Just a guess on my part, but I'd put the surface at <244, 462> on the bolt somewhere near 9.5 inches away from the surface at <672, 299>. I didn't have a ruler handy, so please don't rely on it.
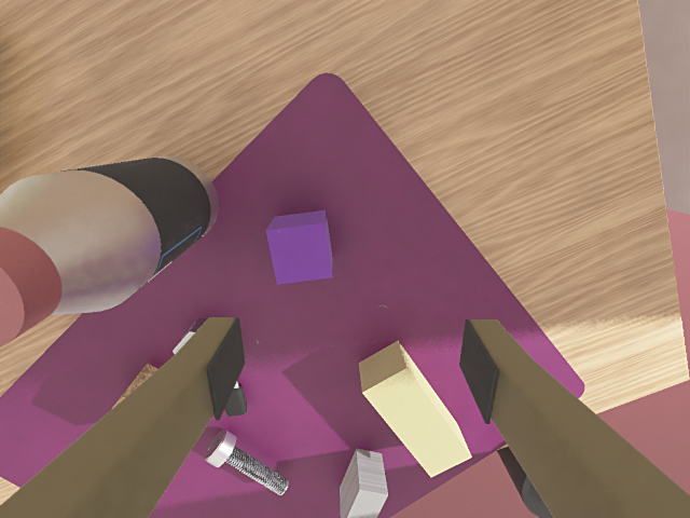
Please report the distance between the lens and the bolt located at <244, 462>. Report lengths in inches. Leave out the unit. 10.1
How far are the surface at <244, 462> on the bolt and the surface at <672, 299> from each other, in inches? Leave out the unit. 12.8
